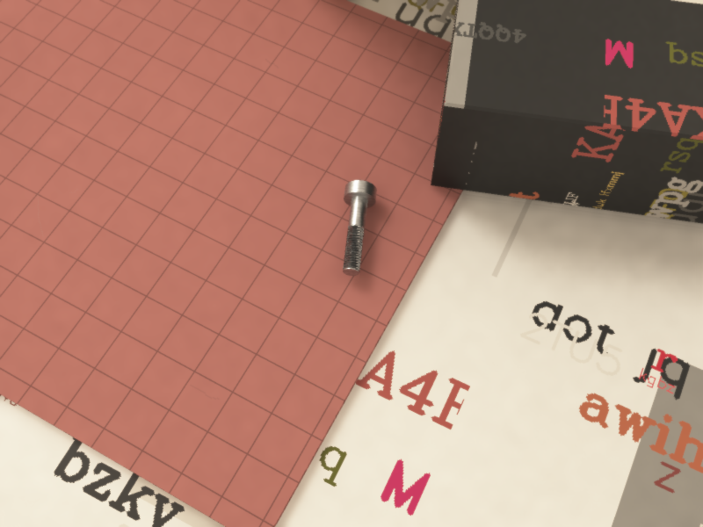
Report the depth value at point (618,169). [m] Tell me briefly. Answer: 0.258m or so.
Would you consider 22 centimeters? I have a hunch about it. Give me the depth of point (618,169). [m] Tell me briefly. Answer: Roughly 0.258m.
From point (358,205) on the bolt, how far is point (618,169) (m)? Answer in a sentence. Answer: It's about 0.087m.
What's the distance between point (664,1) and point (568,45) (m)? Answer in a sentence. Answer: I'd say 0.039m.
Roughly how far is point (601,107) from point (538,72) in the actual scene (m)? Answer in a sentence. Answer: It's about 0.023m.
